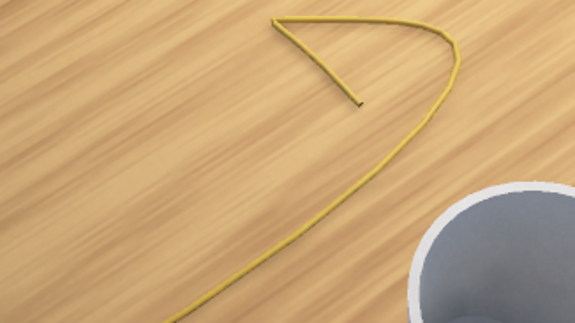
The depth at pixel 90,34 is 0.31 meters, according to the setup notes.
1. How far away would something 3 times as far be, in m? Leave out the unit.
0.93
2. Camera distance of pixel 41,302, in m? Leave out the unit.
0.255
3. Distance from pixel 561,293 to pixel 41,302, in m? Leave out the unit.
0.163
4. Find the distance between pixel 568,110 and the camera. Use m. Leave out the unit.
0.289
